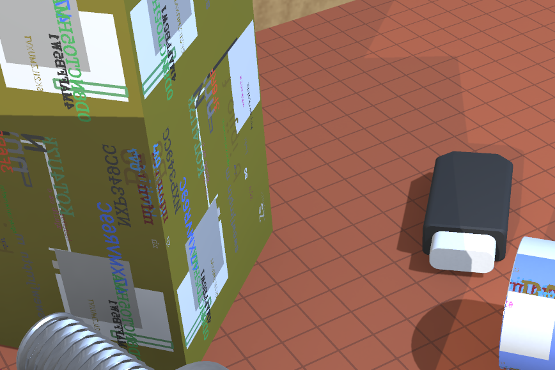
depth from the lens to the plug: 29.5 centimeters
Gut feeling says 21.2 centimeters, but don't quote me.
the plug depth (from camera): 29.5 centimeters
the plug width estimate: 2.3 centimeters
